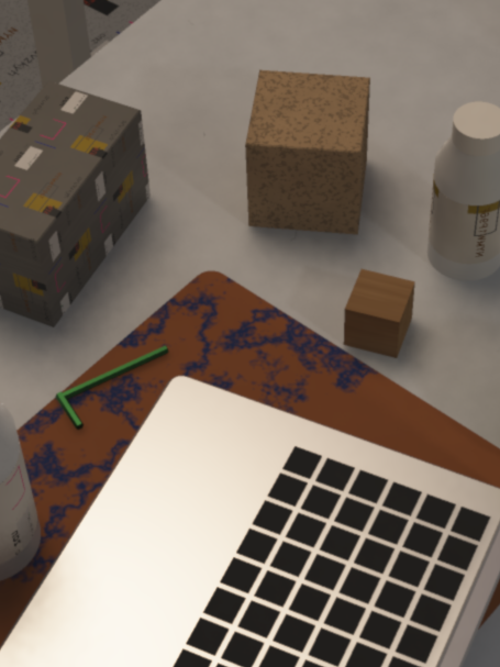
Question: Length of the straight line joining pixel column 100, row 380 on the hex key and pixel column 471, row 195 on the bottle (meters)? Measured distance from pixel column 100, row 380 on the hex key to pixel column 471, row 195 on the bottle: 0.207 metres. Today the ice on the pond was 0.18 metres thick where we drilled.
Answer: 0.207

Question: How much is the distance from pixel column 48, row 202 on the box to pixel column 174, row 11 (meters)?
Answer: 0.243

